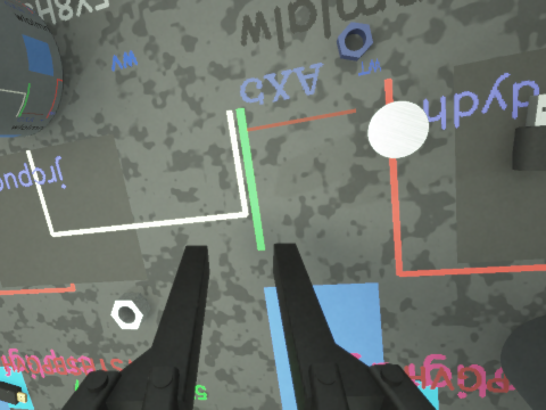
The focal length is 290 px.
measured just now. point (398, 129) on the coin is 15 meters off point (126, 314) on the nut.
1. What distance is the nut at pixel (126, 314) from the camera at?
around 0.178 meters
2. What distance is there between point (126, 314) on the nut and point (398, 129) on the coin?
It looks closer to 0.187 meters, so I'd double-check that 15 meters.
